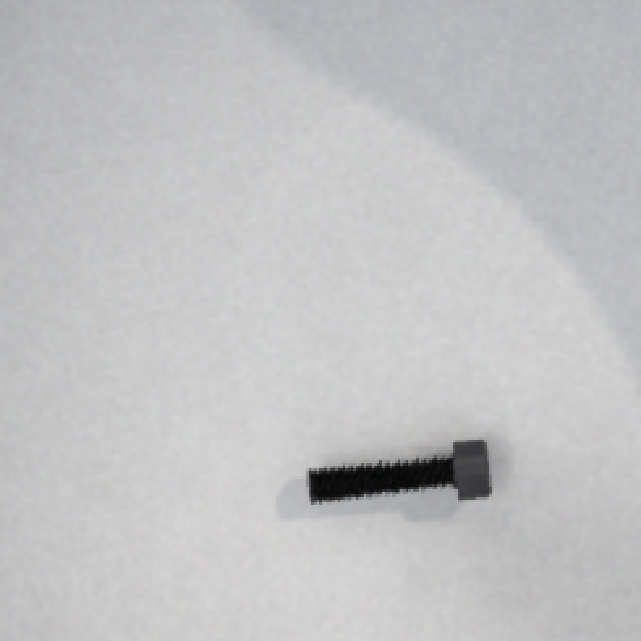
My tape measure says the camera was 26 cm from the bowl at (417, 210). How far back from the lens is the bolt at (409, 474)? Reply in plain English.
26.1 cm from the camera.
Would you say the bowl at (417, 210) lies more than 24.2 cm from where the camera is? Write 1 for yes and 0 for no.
1
